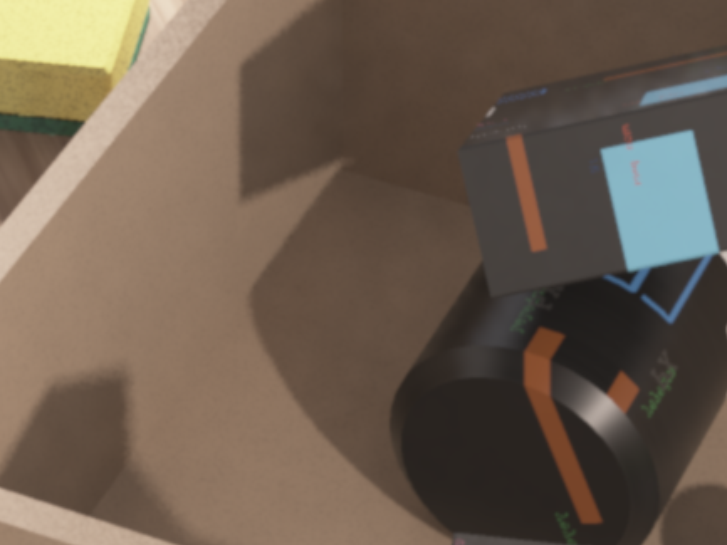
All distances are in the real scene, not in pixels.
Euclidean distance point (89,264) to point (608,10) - 0.185 m
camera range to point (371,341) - 1.123 m
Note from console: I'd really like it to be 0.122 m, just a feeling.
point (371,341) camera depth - 1.123 m
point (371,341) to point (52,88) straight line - 0.142 m
